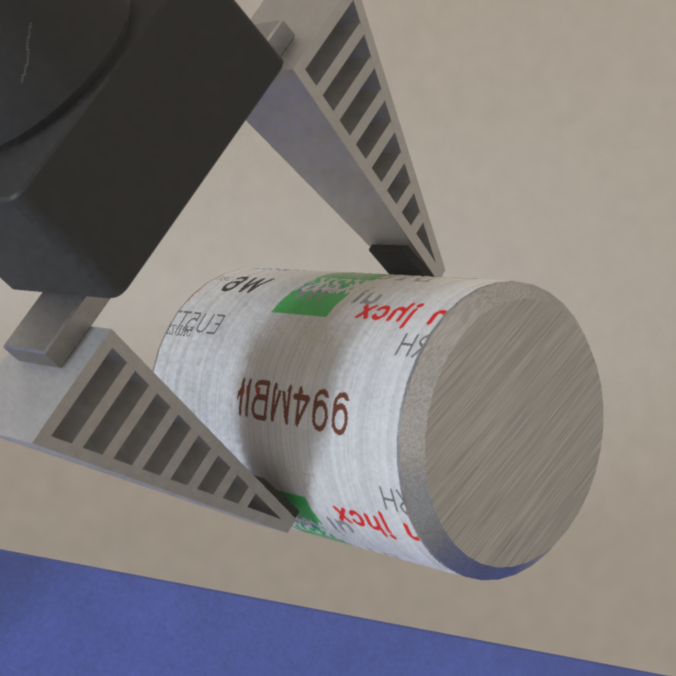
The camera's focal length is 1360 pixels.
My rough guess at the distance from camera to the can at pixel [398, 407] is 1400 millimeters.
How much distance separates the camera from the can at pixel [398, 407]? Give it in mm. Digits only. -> 312
